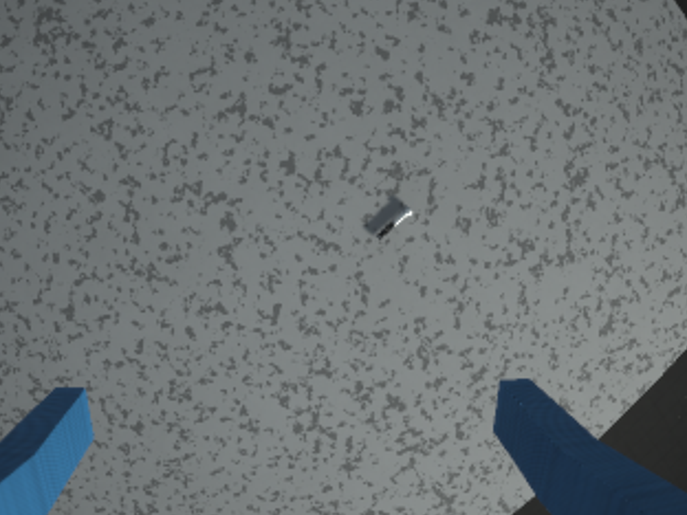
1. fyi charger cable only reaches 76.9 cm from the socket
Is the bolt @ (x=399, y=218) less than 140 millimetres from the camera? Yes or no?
no
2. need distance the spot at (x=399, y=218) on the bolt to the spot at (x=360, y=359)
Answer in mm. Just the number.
61
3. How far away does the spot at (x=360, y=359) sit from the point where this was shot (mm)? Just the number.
230
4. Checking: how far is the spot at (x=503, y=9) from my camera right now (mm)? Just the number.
207
